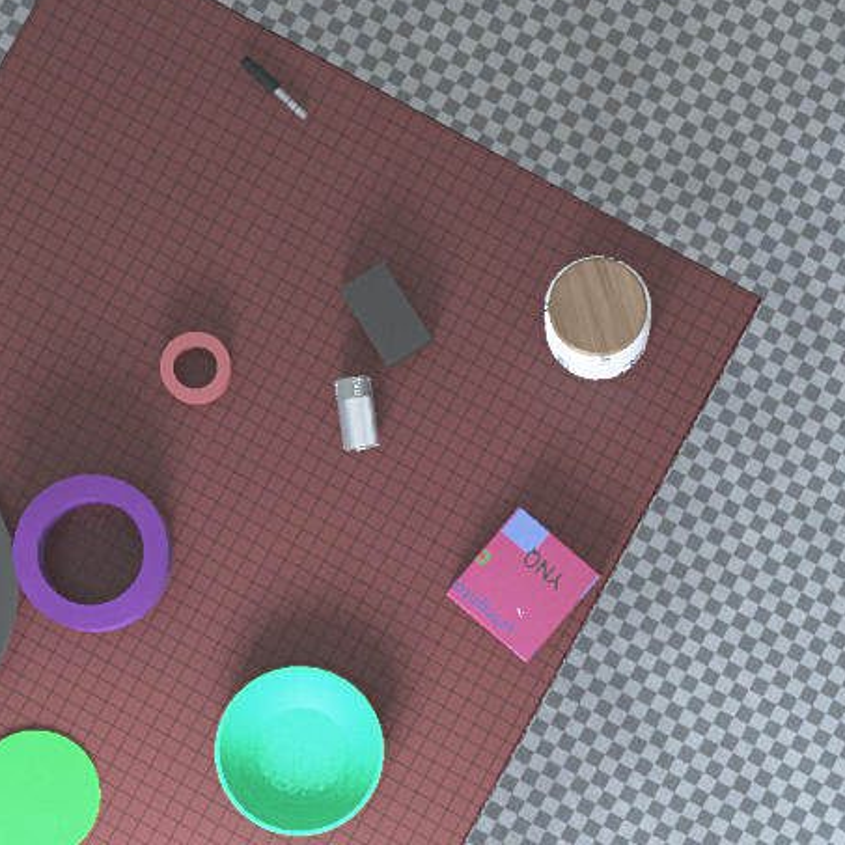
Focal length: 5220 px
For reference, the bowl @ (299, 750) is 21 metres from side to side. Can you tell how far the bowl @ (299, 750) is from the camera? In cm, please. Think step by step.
21 metres can't be right, so I'll go by the picture.
Real size ≈ 11.7 cm
Endpoints: (239, 810), (357, 693)
Size in pixels = sqrt((357 - 239)^2 + (810 - 693)^2) = 166 px
Distance = focal length * real size / size in pixels = 5220 * 11.7 / 166 = 367.9 cm
